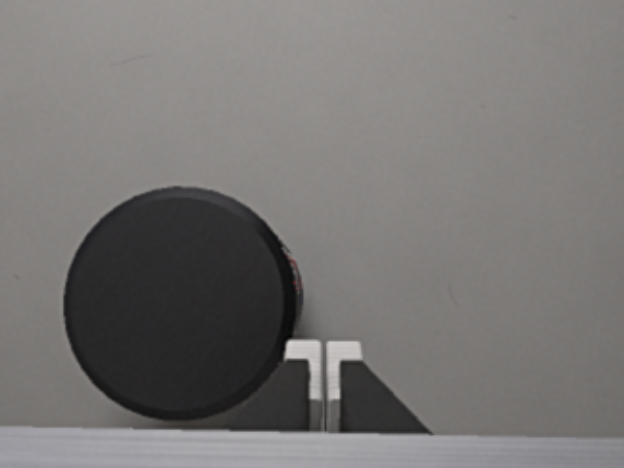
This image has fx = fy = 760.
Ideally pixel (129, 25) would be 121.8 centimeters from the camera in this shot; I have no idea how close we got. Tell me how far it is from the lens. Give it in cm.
35.5 centimeters.
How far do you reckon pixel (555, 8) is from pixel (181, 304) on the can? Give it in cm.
23.3 centimeters.
